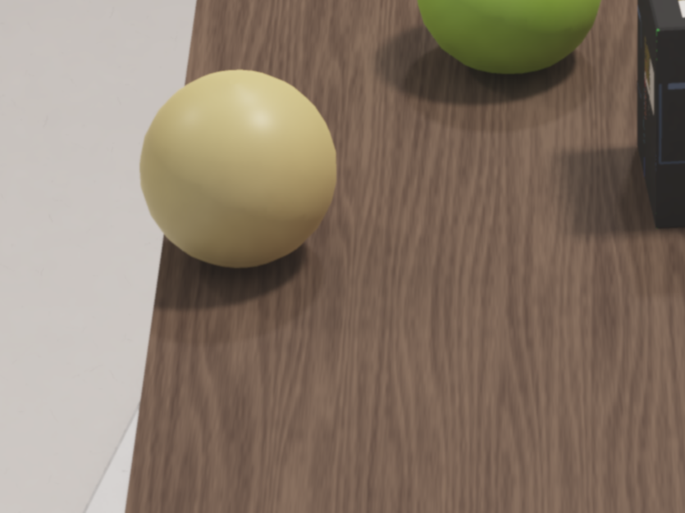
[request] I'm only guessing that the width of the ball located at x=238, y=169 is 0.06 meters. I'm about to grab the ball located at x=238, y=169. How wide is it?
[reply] 0.07 meters
